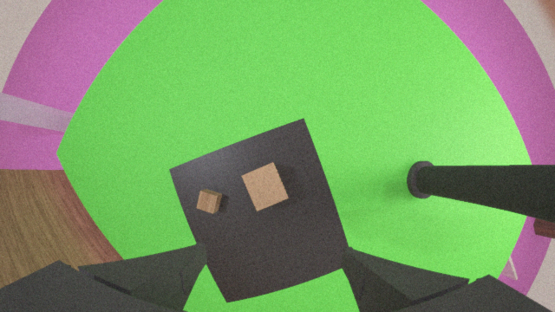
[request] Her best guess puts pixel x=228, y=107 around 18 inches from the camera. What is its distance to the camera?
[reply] About 16.7 inches from the camera.
